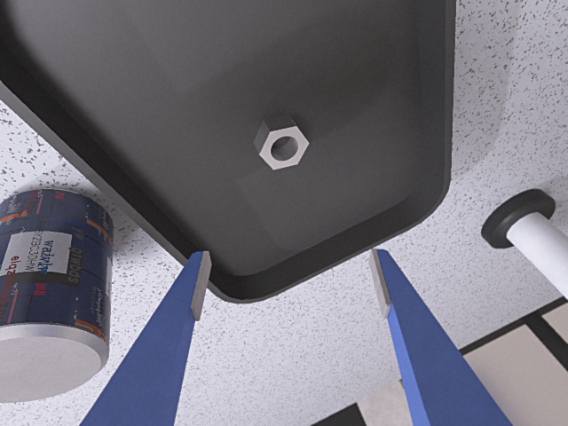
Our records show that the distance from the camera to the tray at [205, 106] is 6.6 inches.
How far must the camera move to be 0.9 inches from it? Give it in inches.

5.7 inches

